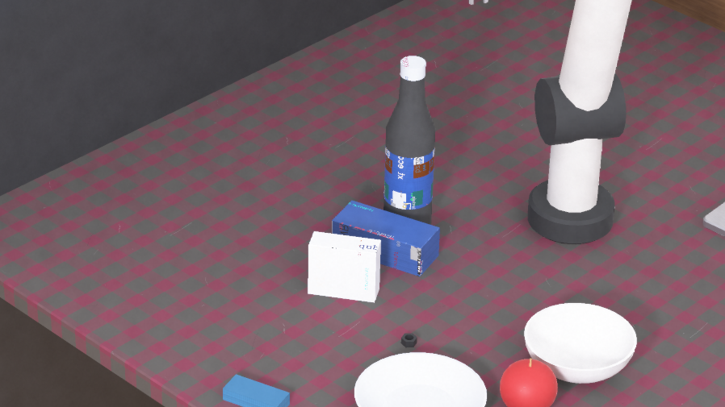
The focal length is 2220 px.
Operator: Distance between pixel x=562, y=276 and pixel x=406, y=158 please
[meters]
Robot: 0.24 meters
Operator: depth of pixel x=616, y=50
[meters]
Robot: 2.58 meters
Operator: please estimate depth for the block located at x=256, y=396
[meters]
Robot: 2.44 meters
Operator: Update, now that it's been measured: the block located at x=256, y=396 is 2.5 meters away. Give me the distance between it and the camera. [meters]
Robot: 2.5 meters
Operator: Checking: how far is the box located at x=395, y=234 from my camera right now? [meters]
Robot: 2.72 meters
